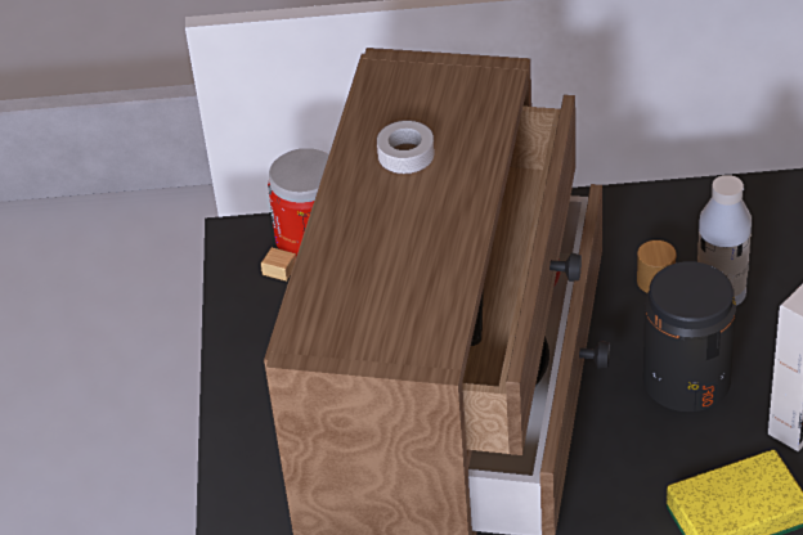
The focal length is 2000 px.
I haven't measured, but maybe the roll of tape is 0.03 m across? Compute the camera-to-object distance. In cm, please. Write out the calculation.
Physical size ≈ 5.2 cm
Edges: (377, 147), (433, 147)
Size in pixels = 433 - 377 = 56 px
Distance from the camera = focal length * physical size / size in pixels = 2000 * 5.2 / 56 = 185.7 cm
